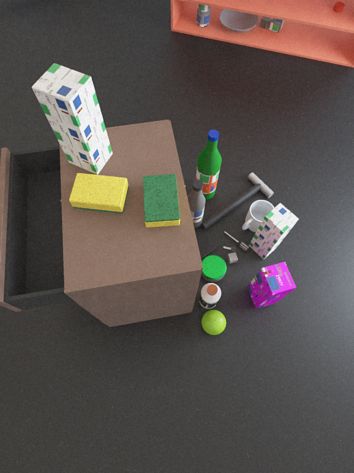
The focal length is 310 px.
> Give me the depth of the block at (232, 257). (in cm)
That's 103.9 cm.
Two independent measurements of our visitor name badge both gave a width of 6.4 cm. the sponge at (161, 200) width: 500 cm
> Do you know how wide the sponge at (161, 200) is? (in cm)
It looks closer to 6.7 cm, so I'd double-check that 500 cm.
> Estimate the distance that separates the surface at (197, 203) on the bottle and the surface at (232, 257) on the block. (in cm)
Somewhere around 22.4 cm.
